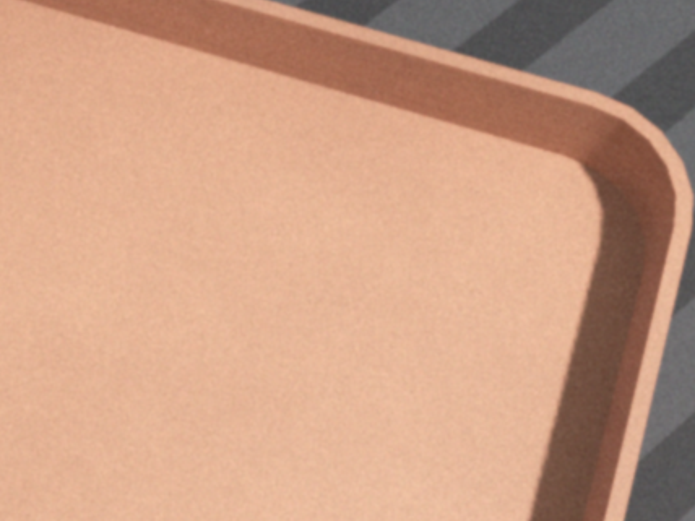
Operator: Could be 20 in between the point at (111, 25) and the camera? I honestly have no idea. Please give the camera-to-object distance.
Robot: Approximately 14.3 in.
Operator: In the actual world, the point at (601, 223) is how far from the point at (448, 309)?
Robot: I get 1.5 in.
